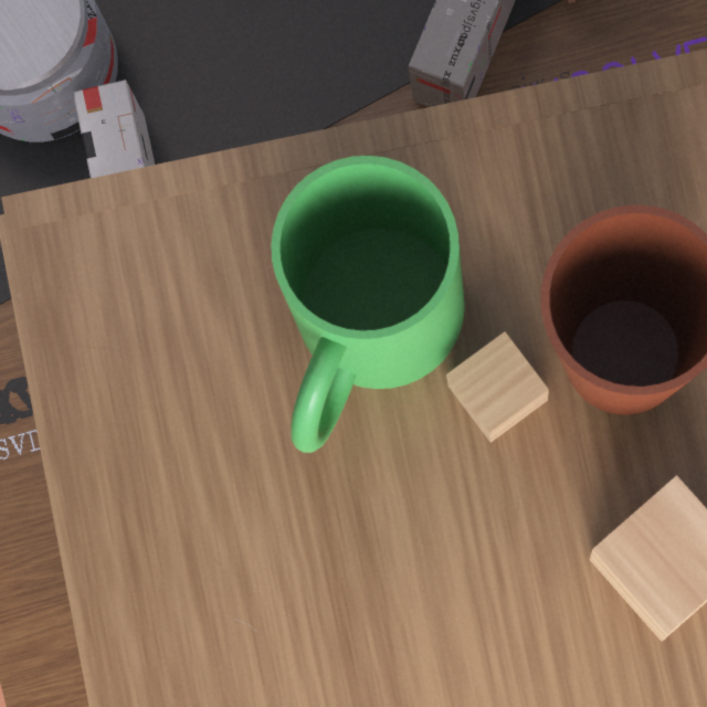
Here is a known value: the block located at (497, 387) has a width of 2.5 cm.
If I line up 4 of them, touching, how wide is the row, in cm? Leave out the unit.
10
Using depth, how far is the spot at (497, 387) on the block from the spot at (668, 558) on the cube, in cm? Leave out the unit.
7.9
